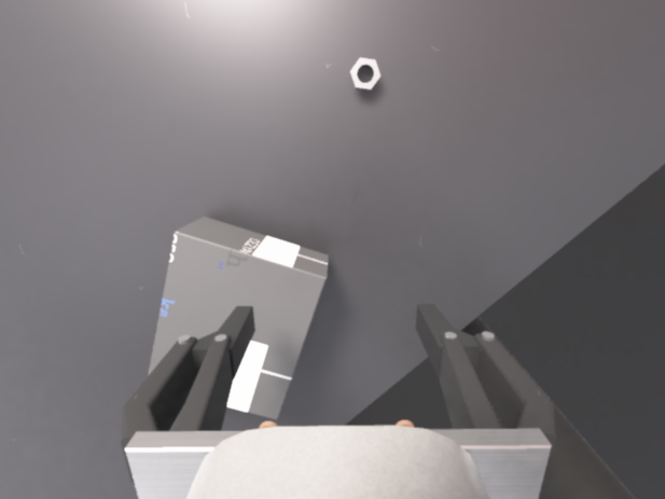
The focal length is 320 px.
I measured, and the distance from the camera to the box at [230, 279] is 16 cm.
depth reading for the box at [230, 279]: 16 cm.
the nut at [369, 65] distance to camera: 16 cm.
